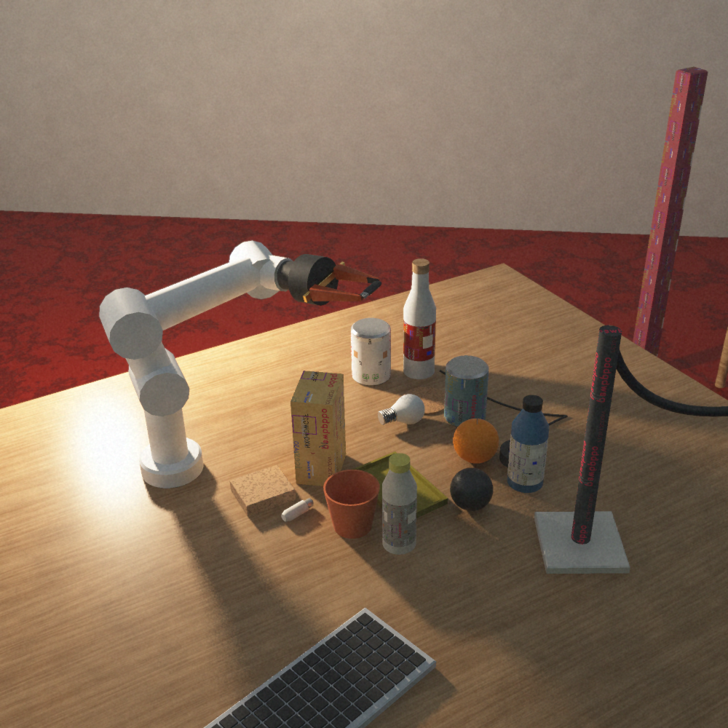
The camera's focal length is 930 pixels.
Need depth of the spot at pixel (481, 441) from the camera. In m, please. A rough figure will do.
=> About 1.5 m.
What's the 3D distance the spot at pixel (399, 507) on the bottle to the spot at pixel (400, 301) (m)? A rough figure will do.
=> About 0.8 m.
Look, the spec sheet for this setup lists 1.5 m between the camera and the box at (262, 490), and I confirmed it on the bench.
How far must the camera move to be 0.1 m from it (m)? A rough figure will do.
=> 1.4 m.
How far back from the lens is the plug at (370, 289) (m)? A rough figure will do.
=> About 1.6 m.
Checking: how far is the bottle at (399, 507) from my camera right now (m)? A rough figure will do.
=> About 1.4 m.
